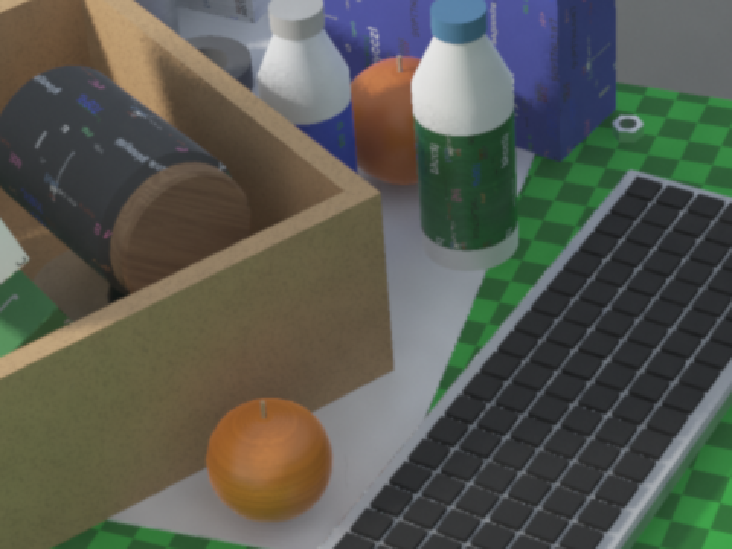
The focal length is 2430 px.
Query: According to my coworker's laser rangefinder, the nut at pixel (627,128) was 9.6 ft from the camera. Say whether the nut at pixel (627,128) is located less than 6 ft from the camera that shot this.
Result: no
